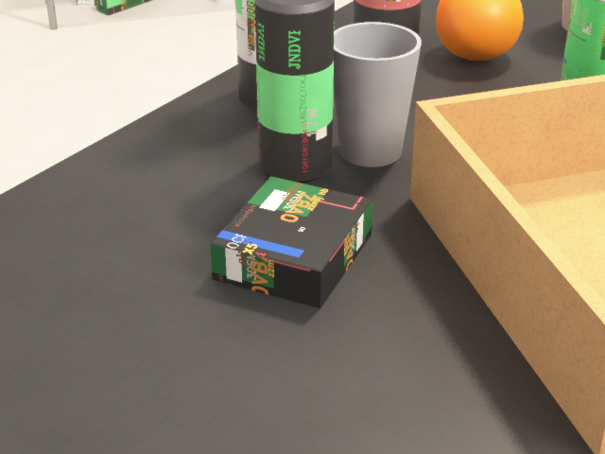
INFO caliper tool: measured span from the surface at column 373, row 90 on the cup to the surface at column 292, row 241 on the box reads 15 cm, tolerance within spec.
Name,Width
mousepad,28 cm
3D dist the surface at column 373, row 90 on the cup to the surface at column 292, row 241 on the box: 15 cm
